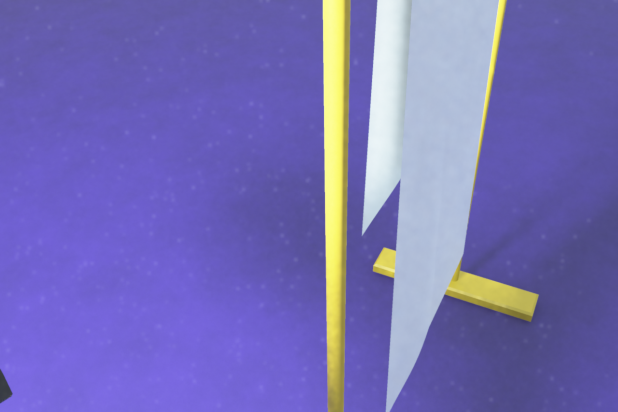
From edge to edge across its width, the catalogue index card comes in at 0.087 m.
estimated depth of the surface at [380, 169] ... 0.337 m
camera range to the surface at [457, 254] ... 0.528 m
